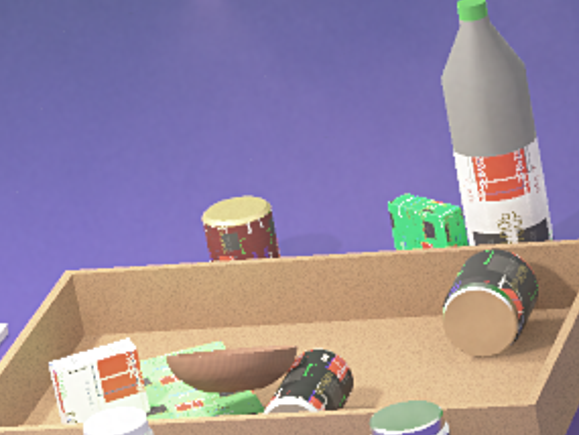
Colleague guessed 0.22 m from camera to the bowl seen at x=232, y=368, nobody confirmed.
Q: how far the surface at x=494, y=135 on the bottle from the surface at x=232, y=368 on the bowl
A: 0.43 m
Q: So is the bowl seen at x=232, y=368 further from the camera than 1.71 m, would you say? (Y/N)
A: Y
